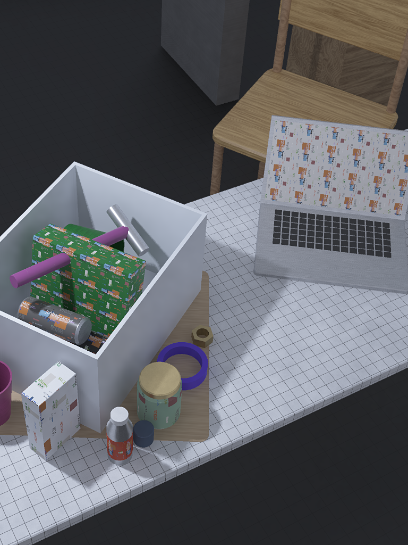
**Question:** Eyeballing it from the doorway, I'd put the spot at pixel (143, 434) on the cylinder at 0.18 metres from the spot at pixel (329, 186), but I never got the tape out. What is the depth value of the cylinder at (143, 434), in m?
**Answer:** 1.53

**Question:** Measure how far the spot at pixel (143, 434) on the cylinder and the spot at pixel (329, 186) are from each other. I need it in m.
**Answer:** 0.76

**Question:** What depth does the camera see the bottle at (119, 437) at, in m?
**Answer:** 1.46

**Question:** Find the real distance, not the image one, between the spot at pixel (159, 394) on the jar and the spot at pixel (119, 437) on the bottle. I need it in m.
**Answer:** 0.1

